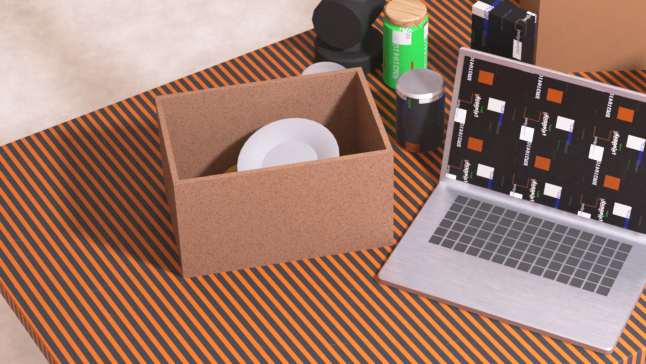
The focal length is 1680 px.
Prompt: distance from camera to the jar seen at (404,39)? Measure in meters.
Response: Around 2.59 metres

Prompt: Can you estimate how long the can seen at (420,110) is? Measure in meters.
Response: Around 0.13 metres

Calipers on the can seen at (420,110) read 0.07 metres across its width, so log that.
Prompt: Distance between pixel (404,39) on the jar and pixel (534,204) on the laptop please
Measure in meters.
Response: Around 0.34 metres

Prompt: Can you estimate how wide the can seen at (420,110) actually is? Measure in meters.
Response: 0.07 metres

